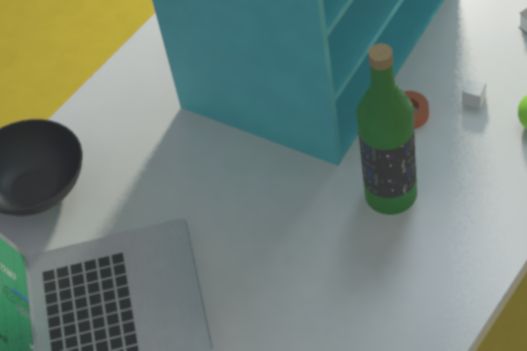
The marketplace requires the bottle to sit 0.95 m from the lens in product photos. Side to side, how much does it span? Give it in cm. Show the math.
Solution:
Depth ~ 170.1 cm
Edge pixels: (358, 131), (413, 127)
Size in pixels = sqrt((413 - 358)**2 + (131 - 127)**2) = 55 px
Focal length ~ 1280 px
Actual size = depth * size in pixels / focal length = 170.1 * 55 / 1280 = 7.3 cm
